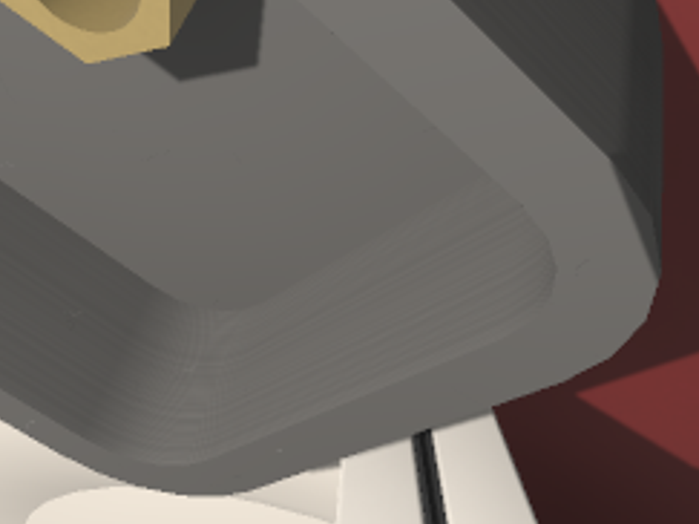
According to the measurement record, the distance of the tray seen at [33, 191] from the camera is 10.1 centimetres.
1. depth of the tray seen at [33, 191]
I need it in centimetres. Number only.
10.1
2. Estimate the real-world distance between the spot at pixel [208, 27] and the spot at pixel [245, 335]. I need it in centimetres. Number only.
3.8
